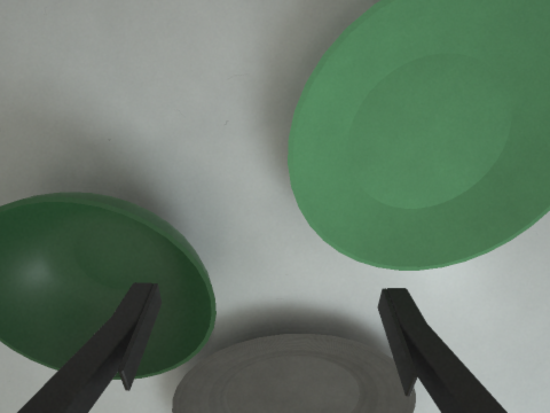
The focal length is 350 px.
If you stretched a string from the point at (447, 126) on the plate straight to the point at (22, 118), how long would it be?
0.246 m
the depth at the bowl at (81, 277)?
0.256 m
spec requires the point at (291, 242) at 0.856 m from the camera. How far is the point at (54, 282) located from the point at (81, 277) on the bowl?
0.018 m
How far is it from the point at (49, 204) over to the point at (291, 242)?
0.153 m
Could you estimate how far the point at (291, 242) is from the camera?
0.249 m
